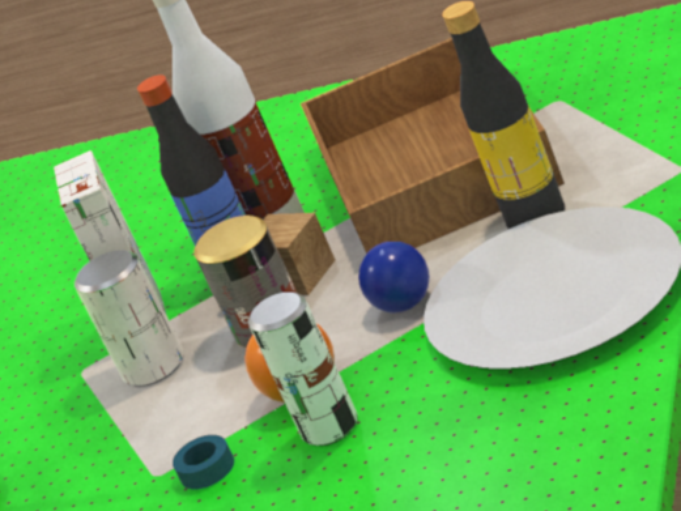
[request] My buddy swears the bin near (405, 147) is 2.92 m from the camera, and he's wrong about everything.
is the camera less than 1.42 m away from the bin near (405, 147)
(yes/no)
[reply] No
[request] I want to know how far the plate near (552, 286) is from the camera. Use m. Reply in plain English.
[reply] Looks like 1.8 m.
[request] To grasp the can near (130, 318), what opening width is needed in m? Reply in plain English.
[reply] Approximately 0.06 m.
